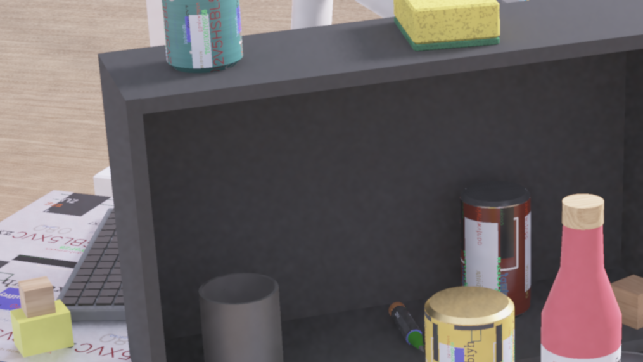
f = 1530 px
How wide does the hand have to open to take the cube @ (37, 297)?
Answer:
My estimate is 3.2 cm.
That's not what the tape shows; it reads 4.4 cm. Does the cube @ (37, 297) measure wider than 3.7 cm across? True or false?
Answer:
true
